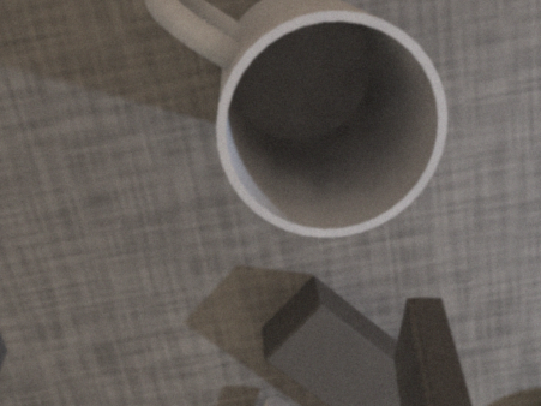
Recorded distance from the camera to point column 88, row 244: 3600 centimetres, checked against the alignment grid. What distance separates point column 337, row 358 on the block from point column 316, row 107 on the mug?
12.7 centimetres
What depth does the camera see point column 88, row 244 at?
It looks closer to 33.9 centimetres, so I'd double-check that 3600 centimetres.
